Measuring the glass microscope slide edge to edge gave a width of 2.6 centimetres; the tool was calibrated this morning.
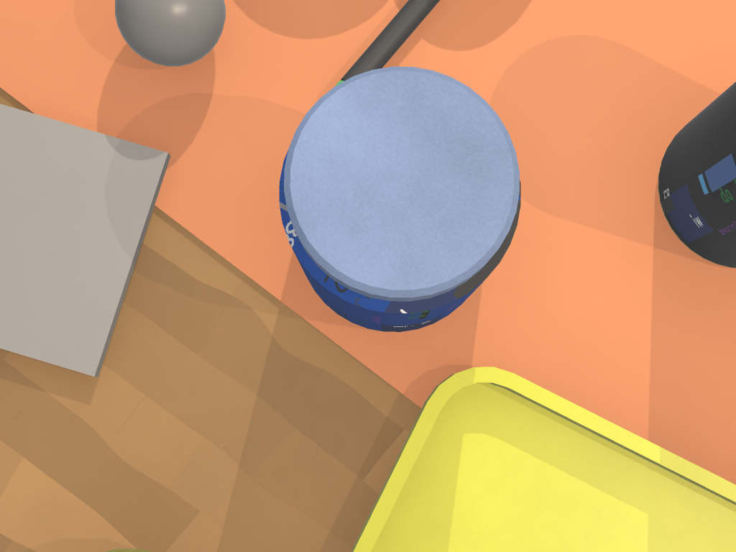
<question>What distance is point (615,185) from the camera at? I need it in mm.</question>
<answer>405 mm or so.</answer>
